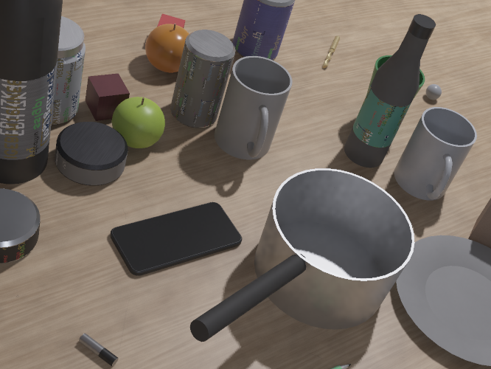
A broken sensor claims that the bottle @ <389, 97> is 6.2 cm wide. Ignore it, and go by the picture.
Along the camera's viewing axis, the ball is 129.1 cm out.
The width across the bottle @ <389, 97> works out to 5.8 cm.
